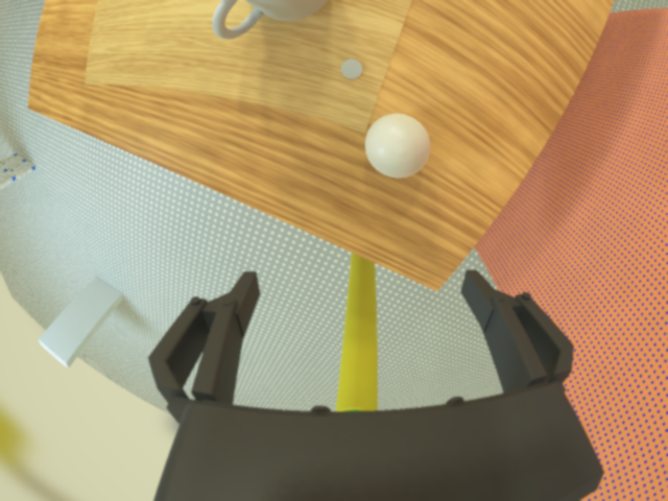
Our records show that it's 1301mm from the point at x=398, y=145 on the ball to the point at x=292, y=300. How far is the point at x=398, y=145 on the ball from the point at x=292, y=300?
1301mm
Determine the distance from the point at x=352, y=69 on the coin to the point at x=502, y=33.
146mm
